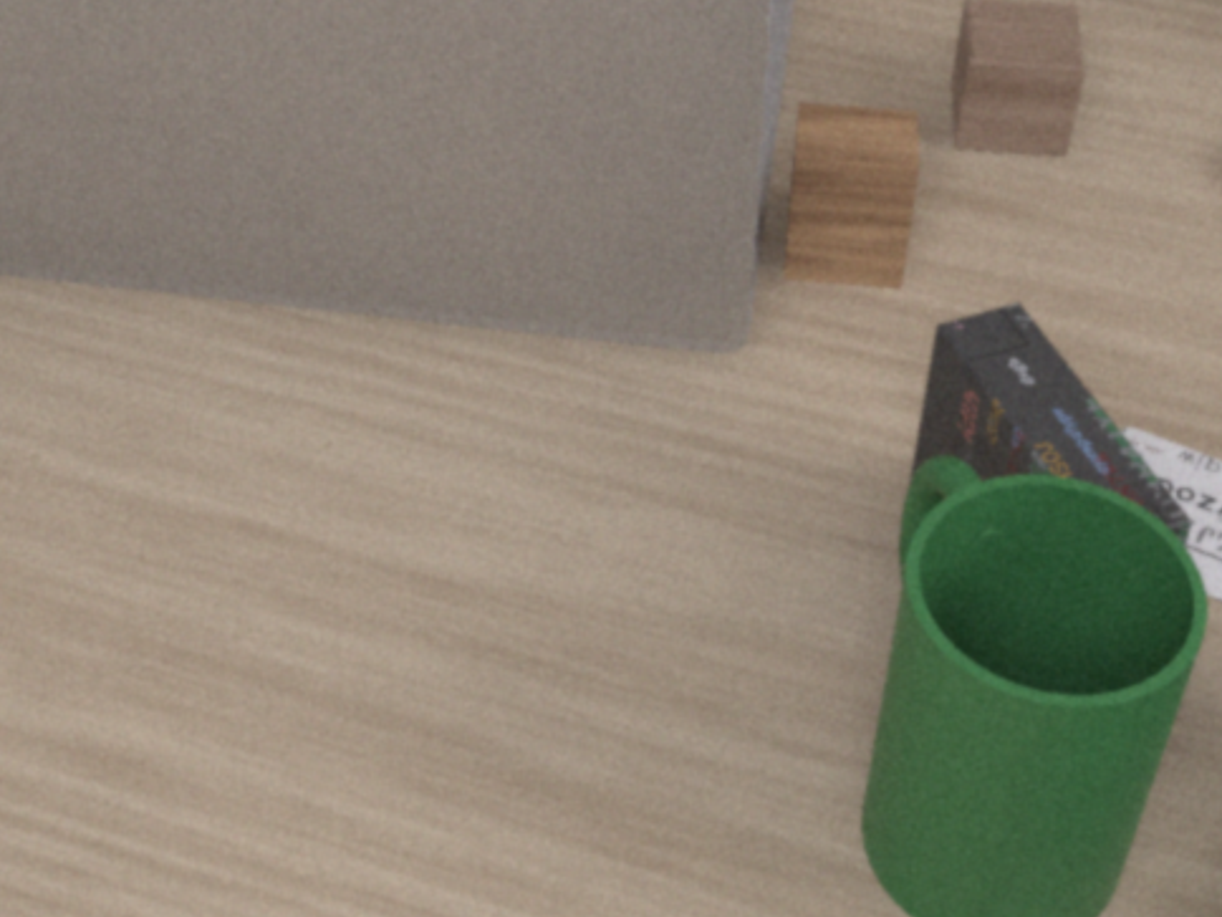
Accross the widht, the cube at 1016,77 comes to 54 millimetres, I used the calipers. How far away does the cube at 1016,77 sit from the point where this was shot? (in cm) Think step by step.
Physical size = 5.4 cm (from the question)
Opposite edges: (952, 73), (1081, 81)
Apparent size = sqrt((1081 - 952)^2 + (81 - 73)^2) = 129 px
Focal length: about 2050 px
Depth = focal length * physical size / apparent size = 2050 * 5.4 / 129 = 85.8 cm
